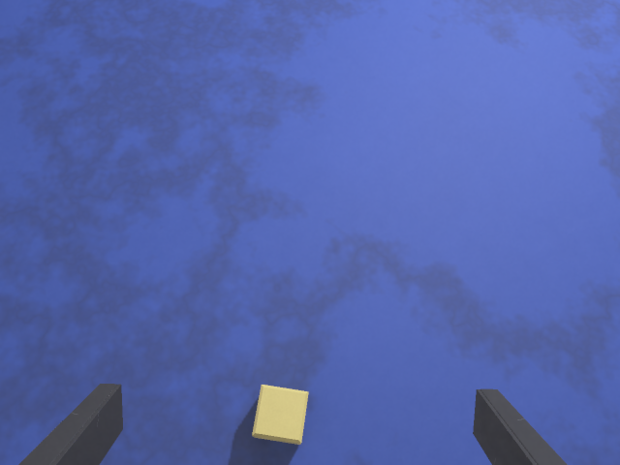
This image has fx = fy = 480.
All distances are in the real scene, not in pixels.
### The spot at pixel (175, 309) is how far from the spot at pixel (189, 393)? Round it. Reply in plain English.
4 centimetres

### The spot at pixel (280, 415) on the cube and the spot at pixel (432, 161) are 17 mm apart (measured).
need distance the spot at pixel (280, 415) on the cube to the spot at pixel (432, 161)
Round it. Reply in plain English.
Roughly 17 centimetres. The 17 mm figure must have the wrong number or unit.

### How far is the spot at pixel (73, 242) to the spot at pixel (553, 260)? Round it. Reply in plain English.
About 26 centimetres.

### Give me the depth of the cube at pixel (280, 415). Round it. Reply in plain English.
Depth: 20 centimetres.

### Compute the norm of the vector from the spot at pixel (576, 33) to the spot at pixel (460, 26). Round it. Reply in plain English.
Close to 8 centimetres.

